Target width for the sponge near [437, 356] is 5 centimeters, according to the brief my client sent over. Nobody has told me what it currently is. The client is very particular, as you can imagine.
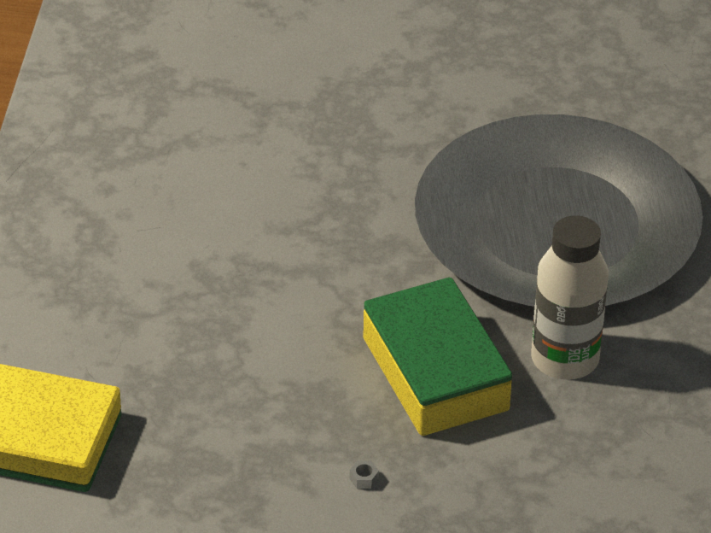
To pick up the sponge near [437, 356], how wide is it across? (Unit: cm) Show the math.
Depth: about 181.1 cm
Edges: (389, 383), (483, 328)
Size in the image = sqrt((483 - 389)^2 + (383 - 328)^2) = 109 px
Focal length: about 2800 px
True size = depth * size in the image / focal length = 181.1 * 109 / 2800 = 7.0 cm
